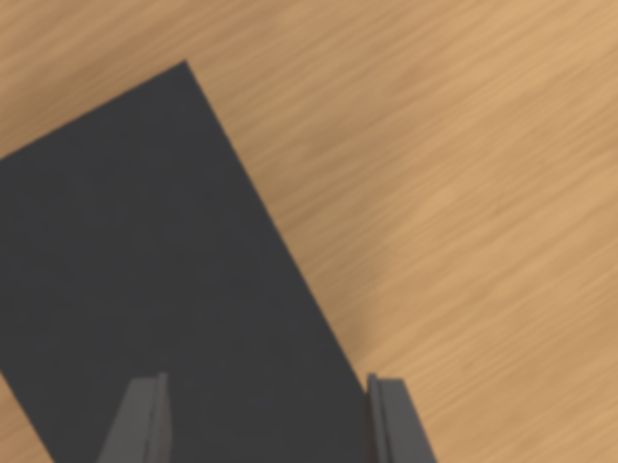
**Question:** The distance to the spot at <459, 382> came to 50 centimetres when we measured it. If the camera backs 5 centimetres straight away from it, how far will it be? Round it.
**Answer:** 55 centimetres

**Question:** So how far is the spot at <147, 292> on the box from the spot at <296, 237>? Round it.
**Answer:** roughly 15 centimetres

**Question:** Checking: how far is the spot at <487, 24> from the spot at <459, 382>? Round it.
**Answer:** roughly 18 centimetres

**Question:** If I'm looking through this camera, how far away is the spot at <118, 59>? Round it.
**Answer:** roughly 46 centimetres

